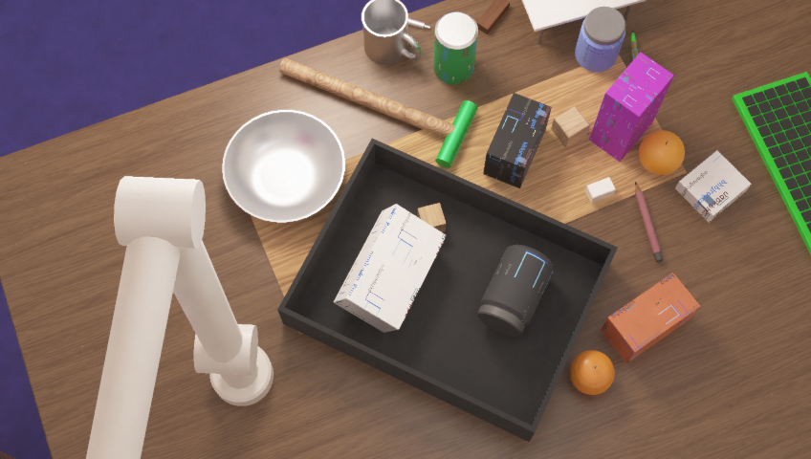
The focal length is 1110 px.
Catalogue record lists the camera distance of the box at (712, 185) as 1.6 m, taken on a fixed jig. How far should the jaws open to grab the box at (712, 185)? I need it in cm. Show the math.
Depth ≈ 160.0 cm (given)
Edges: (692, 206), (733, 165)
Apparent size = sqrt((733 - 692)^2 + (206 - 165)^2) = 58 px
Actual size = depth * apparent size / focal length = 160.0 * 58 / 1110 = 8.4 cm
